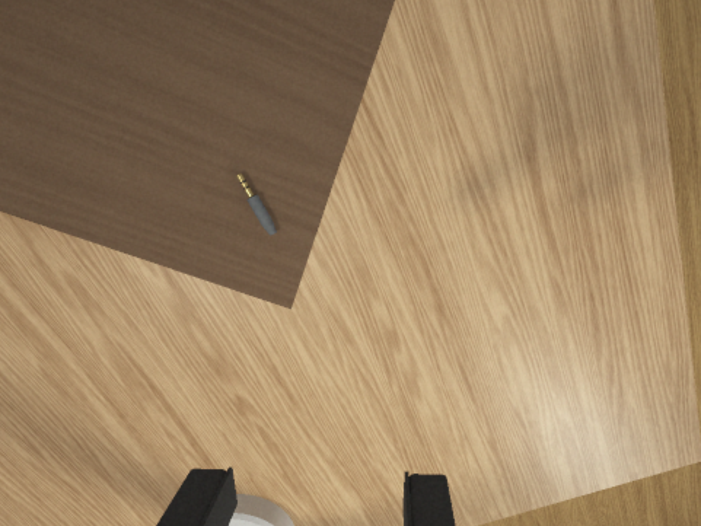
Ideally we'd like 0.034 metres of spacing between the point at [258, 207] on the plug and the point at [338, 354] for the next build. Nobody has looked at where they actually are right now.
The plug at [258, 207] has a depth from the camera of 0.237 metres.
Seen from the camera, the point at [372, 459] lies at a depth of 0.301 metres.
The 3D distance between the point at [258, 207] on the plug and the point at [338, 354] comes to 0.111 metres.
